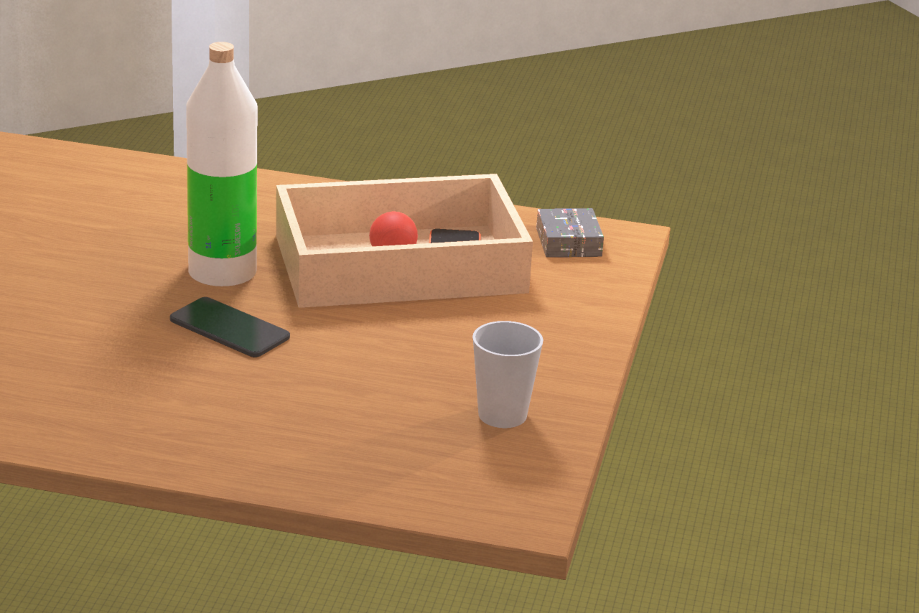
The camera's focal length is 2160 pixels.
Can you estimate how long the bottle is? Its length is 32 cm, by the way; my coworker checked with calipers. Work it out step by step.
Real size = 32.0 cm (from the question)
There's nothing to calculate: the length is 32.0 cm.
